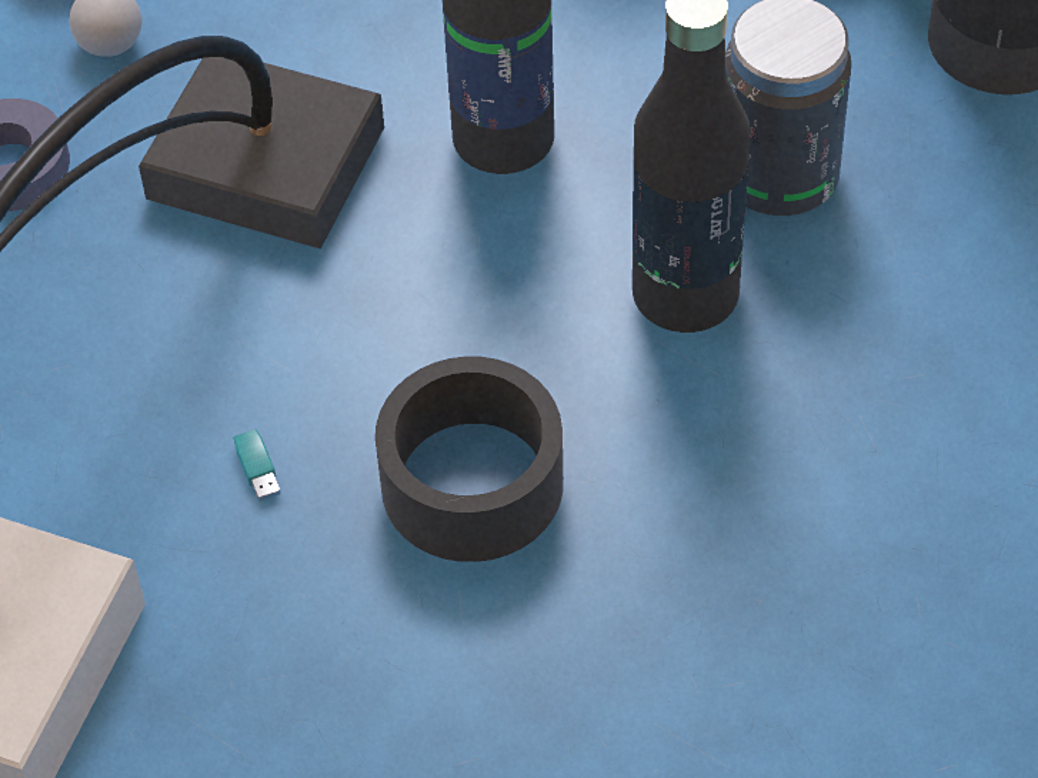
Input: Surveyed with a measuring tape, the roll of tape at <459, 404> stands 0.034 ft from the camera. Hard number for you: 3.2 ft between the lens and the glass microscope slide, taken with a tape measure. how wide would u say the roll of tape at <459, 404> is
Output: It measures about 0.3 ft.
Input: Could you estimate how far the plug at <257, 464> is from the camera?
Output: Roughly 4.6 ft.
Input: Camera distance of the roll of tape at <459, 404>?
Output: That 0.034 ft doesn't fit this picture. I'd estimate 4.6 ft.
